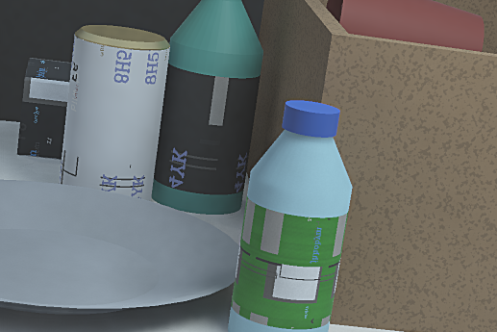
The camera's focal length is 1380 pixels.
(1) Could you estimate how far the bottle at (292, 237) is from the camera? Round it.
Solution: 0.74m
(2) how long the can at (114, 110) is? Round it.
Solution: 0.12m
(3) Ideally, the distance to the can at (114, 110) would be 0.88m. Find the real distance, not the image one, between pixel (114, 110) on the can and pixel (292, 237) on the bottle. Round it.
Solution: 0.25m
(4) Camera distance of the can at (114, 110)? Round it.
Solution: 0.94m
